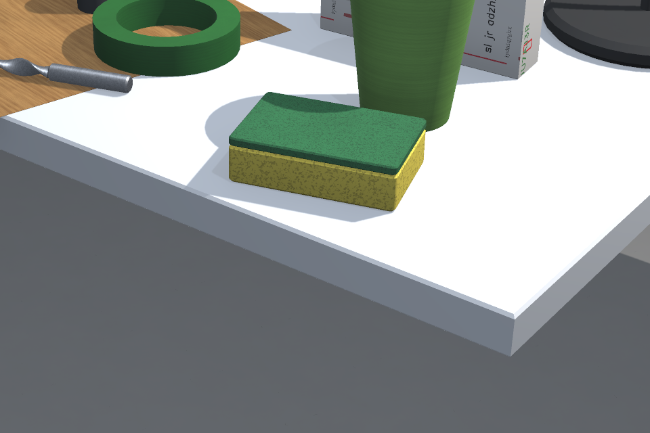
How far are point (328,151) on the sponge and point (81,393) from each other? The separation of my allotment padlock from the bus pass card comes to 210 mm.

The distance is about 1157 mm.

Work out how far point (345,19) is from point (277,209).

That's roughly 275 mm.

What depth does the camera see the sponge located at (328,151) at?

The sponge located at (328,151) sits about 969 mm away.

